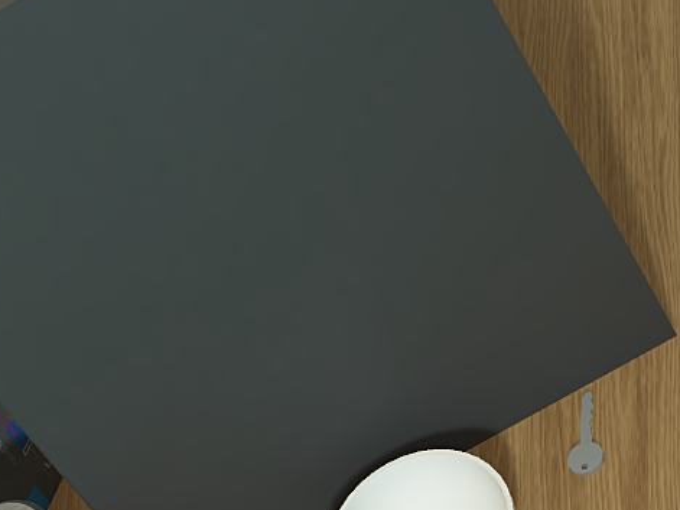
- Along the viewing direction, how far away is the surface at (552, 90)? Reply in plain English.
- 5.7 feet, roughly.
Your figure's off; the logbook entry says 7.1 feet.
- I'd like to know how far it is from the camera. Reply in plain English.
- 7.1 feet, going by the figure you gave.
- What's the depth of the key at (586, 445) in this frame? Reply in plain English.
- The depth is 6.4 feet.
